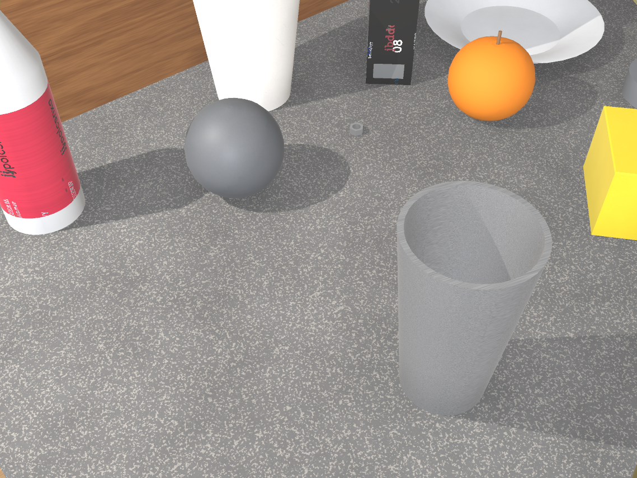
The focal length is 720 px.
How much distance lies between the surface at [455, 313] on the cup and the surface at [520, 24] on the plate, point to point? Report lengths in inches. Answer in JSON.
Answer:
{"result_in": 17}
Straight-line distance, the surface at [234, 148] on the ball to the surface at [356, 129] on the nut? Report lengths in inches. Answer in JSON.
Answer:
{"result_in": 5.2}
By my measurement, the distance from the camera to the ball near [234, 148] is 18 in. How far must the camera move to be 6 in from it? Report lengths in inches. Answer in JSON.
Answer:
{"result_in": 12}
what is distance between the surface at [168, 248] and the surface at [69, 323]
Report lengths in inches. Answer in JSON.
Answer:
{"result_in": 3.1}
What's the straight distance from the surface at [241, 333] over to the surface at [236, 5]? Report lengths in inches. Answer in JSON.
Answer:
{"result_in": 9}
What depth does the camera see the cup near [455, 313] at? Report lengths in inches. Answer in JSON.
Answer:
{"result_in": 12.3}
